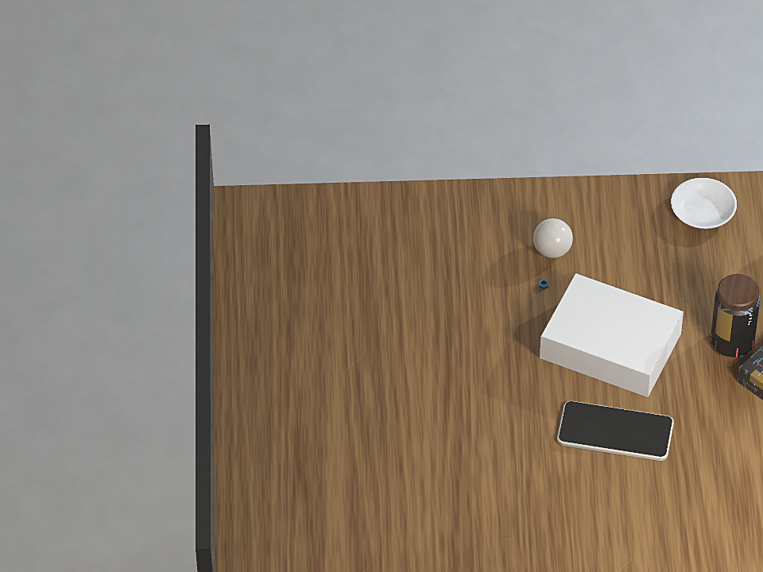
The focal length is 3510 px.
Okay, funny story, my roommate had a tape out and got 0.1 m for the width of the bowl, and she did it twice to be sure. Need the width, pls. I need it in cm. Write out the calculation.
True size = 10.0 cm, as given
There's nothing to calculate: the width is 10.0 cm.
